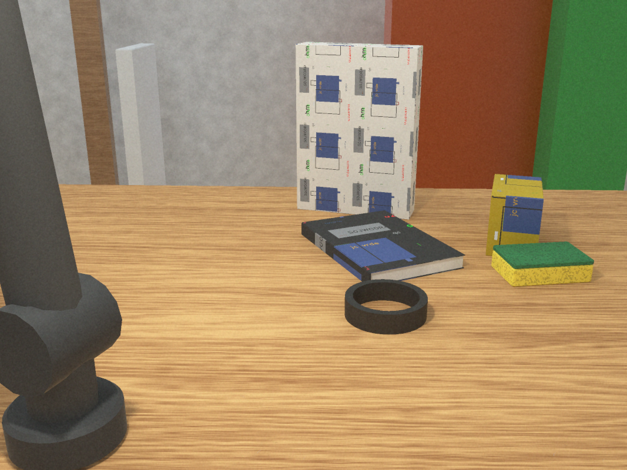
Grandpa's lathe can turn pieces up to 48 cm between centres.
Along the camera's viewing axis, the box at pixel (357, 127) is 104.5 cm out.
